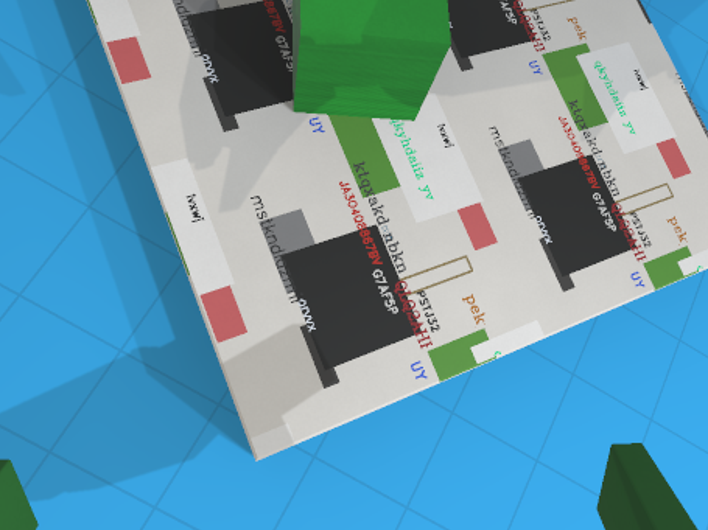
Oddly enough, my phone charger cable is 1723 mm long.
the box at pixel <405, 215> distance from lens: 184 mm
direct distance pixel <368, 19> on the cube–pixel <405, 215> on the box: 57 mm
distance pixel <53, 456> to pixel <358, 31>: 147 mm
